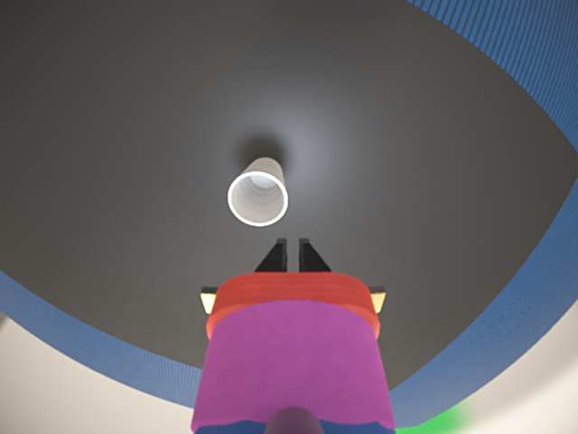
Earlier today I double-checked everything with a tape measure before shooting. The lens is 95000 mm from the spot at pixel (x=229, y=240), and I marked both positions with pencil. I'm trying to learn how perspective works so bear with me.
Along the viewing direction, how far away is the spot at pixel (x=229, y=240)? It looks closer to 503 mm, so I'd double-check that 95000 mm.
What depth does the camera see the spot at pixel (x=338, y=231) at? roughly 485 mm
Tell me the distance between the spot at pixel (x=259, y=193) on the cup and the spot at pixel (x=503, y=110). roughly 469 mm
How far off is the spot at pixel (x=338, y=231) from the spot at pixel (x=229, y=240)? roughly 206 mm
